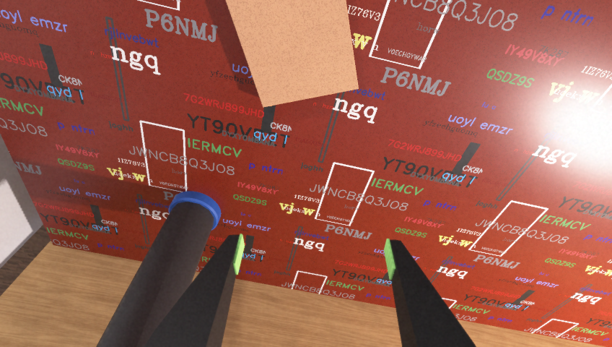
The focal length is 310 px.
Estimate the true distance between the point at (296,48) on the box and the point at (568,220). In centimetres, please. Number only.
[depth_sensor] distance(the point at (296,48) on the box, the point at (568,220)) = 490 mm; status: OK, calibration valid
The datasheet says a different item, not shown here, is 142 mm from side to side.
49

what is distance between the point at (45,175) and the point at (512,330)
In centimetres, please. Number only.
96.4

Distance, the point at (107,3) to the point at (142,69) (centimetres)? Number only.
7.4

